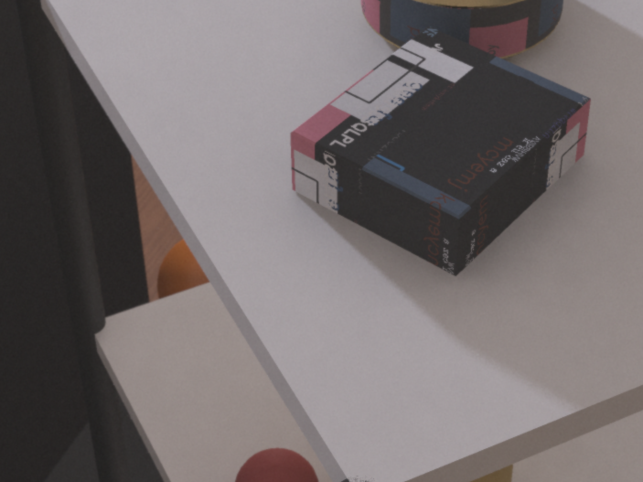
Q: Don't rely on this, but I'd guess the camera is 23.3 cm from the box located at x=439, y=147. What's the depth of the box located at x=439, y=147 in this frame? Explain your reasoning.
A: Actual size ≈ 8.1 cm
Opposite edges: (344, 92), (540, 196)
Apparent size = √((540 − 344)² + (196 − 92)²) = 222 px
Focal length ≈ 1560 px
Depth = focal length × actual size / apparent size = 1560 × 8.1 / 222 = 56.9 cm
